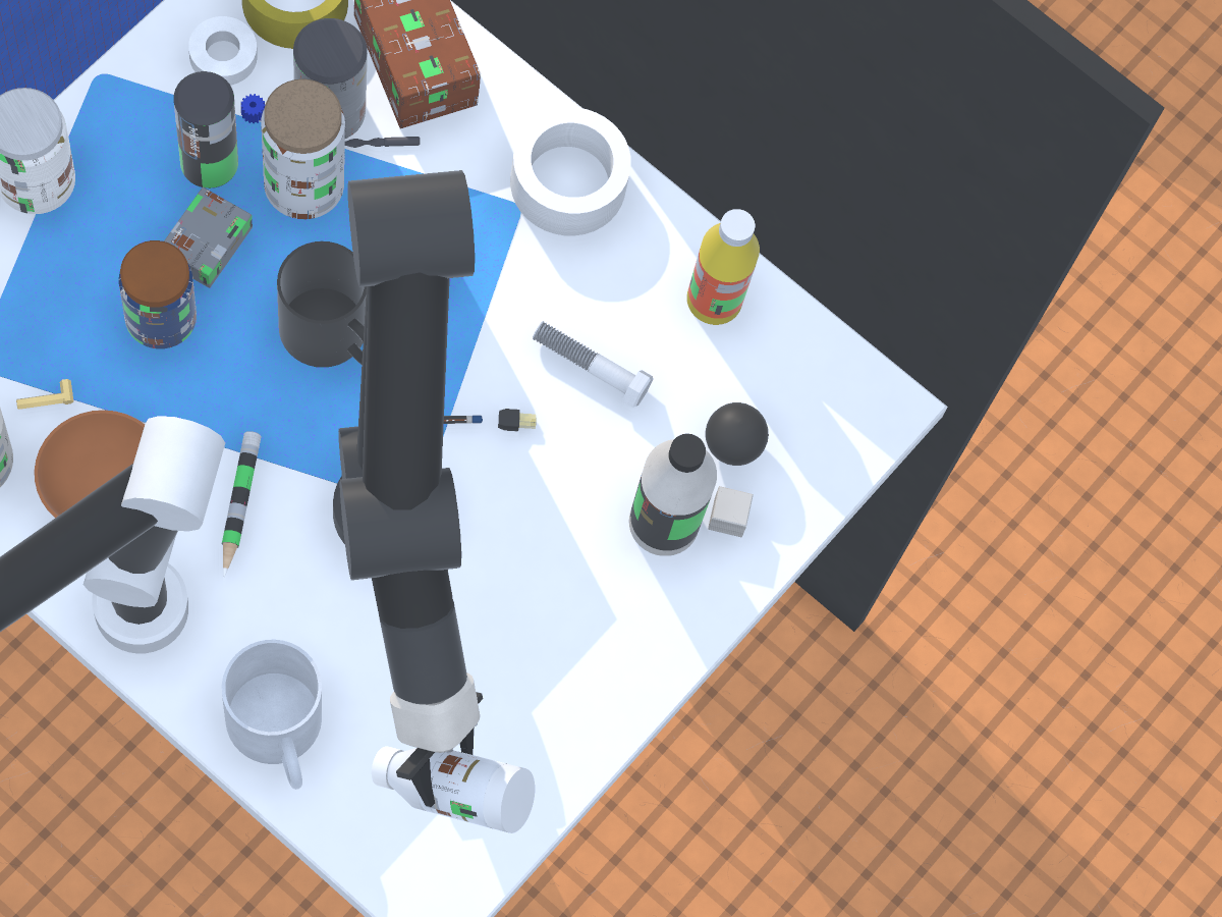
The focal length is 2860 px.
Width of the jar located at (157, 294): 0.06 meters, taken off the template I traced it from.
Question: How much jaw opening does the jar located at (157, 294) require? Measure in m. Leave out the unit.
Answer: 0.06

